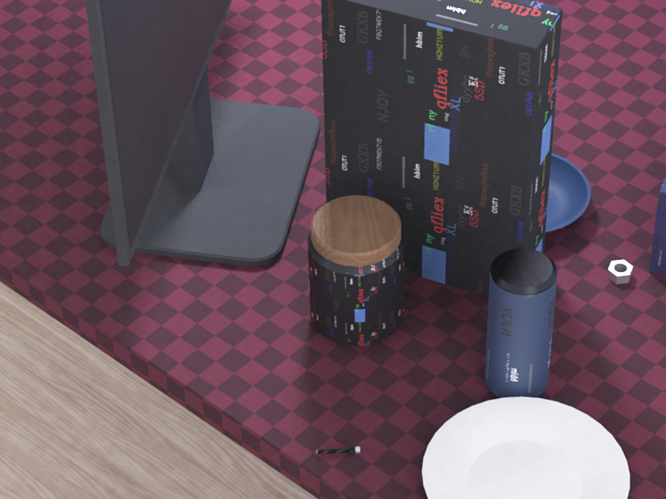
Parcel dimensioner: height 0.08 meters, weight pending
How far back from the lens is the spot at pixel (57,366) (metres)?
approximately 2.8 meters
